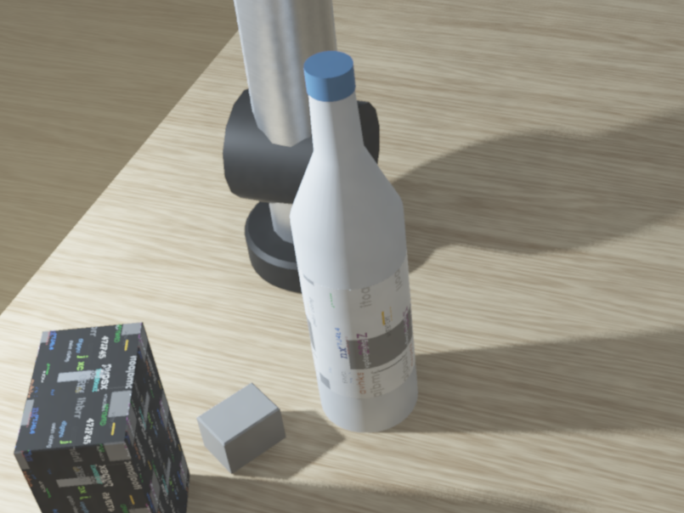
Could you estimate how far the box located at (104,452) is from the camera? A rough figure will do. Estimated at 26 inches.
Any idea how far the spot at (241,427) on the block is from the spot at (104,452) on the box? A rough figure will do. Somewhere around 7 inches.
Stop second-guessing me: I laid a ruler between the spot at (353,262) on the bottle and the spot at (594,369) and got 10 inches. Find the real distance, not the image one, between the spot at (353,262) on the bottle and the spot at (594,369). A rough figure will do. Straight line: 10 inches.
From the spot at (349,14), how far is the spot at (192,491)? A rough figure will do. It comes to 27 inches.
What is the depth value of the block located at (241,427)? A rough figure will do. 32 inches.
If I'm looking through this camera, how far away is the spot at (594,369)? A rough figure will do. That's 34 inches.
